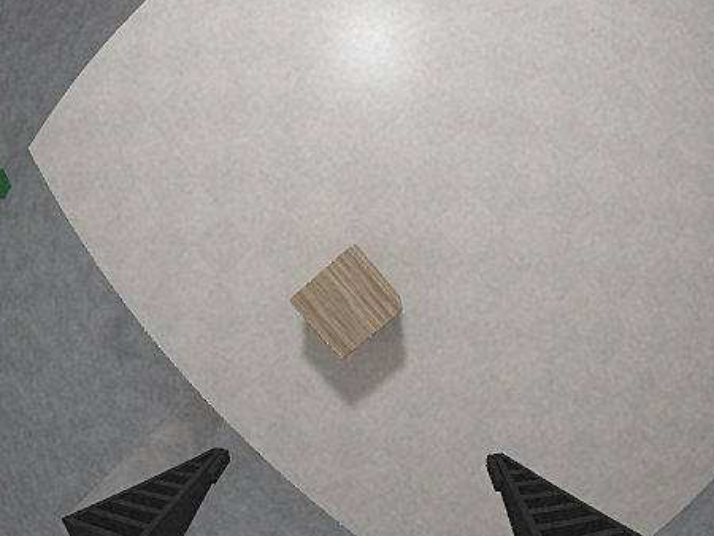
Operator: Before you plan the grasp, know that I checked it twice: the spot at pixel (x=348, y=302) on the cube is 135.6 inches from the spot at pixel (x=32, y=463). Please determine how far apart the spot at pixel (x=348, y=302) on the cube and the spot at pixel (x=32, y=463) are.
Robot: 135.6 inches
